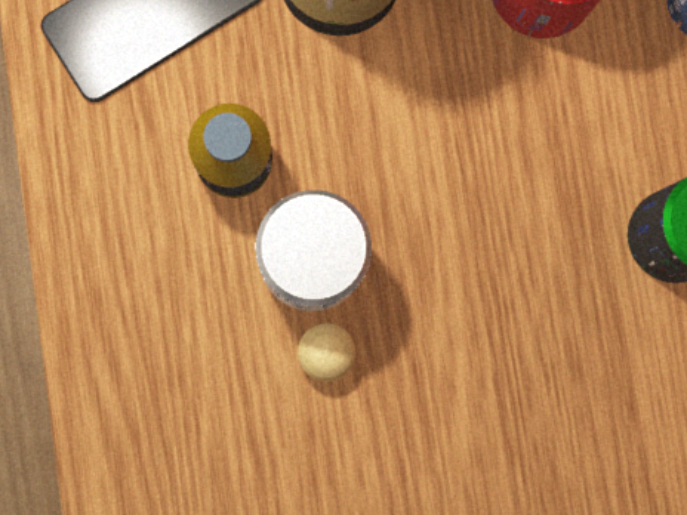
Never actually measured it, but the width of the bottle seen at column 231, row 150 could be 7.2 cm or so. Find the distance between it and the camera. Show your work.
True span: about 5.4 cm
Endpoints: (188, 150), (271, 150)
Span in pixels = 271 - 188 = 83 px
Focal length: about 1680 px
Depth = focal length * true span / span in pixels = 1680 * 5.4 / 83 = 109.3 cm
